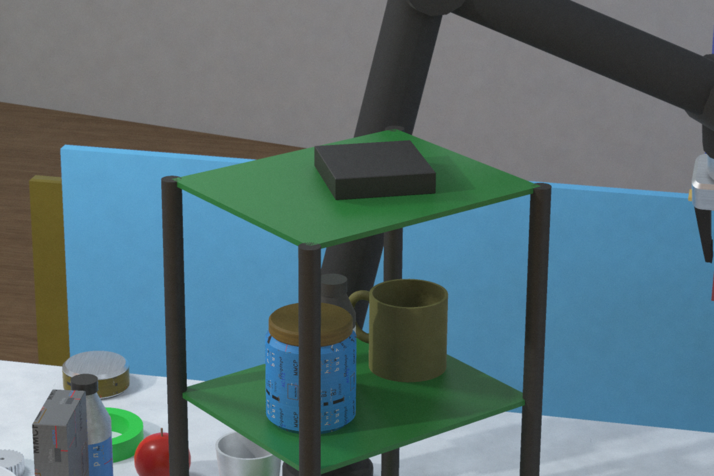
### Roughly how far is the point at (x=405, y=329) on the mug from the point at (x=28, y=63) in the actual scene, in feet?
13.9

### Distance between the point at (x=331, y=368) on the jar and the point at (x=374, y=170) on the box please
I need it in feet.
0.6

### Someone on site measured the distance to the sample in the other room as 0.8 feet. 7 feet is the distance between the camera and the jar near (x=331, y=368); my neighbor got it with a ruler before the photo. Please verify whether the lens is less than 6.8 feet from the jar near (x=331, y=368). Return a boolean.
false

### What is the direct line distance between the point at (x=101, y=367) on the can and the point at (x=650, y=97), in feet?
10.7

